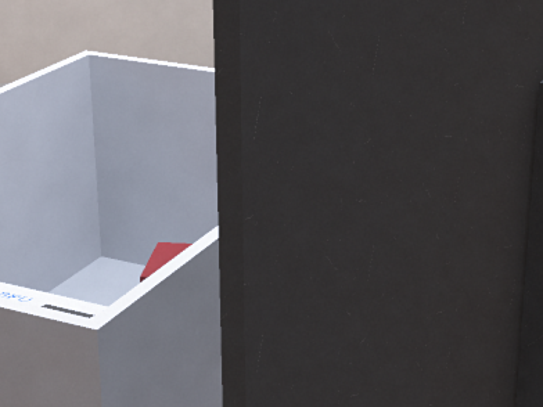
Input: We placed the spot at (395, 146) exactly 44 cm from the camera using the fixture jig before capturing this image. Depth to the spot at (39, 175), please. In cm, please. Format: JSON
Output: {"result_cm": 97.4}
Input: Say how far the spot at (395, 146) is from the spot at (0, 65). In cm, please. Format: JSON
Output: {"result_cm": 349.5}
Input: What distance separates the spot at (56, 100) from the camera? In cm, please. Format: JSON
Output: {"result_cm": 97.8}
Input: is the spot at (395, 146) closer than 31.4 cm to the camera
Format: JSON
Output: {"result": false}
